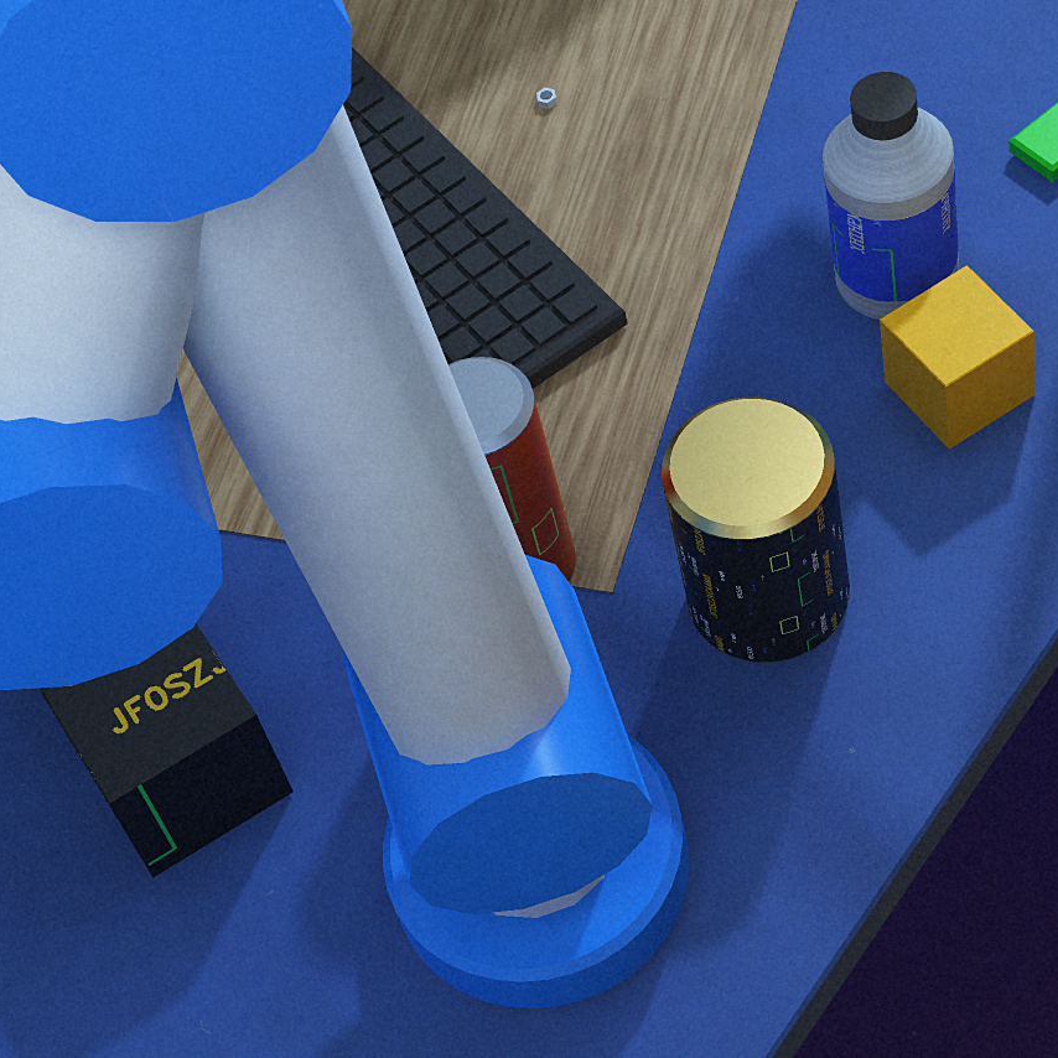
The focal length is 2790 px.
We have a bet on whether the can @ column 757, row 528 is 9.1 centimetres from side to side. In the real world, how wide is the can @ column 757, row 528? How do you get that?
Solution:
Distance from the camera ≈ 119.8 cm
Edge pixels: (676, 543), (840, 516)
Span in pixels = √((840 - 676)² + (543 - 516)²) = 166 px
Real span = distance from the camera × span in pixels / focal length = 119.8 × 166 / 2790 = 7.1 cm
